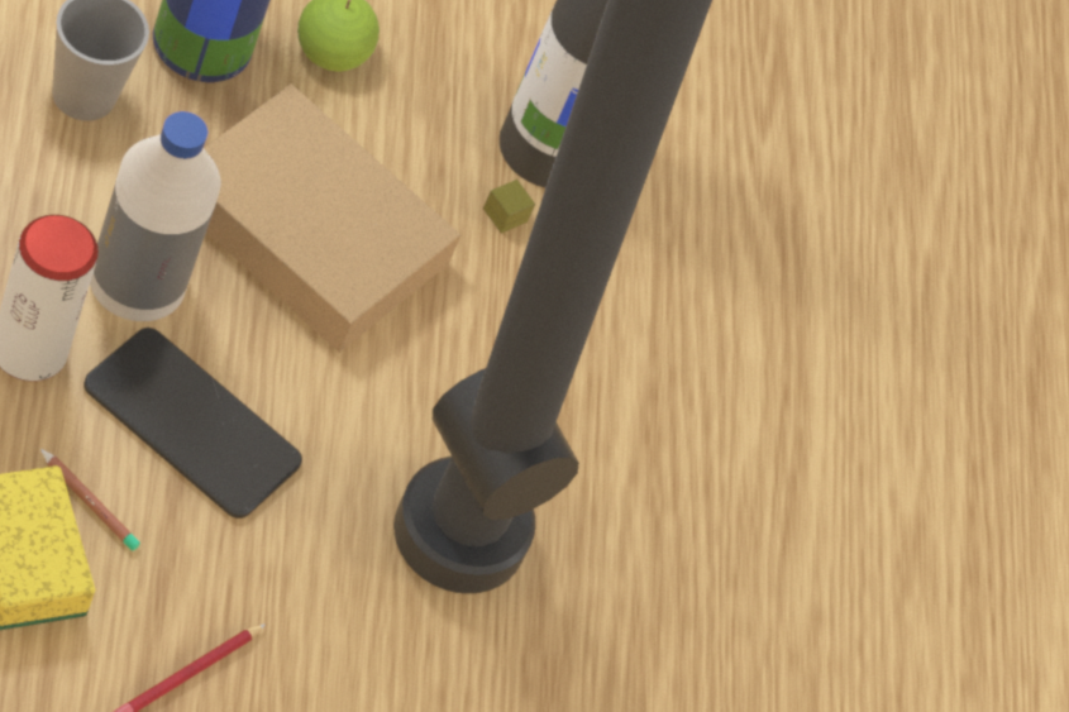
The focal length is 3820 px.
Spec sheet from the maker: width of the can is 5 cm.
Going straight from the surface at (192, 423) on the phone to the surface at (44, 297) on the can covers 15 cm.
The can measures 5 cm across.
